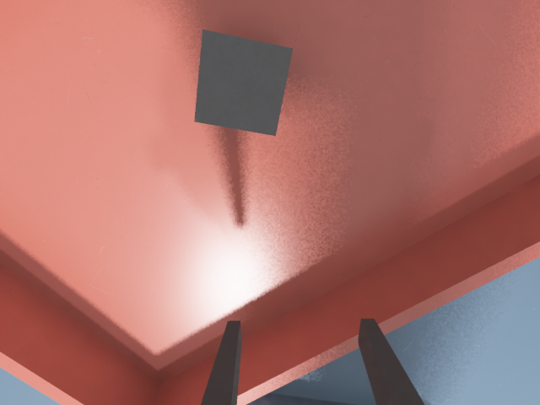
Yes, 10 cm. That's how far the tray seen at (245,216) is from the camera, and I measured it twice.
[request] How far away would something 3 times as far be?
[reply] 30 cm.
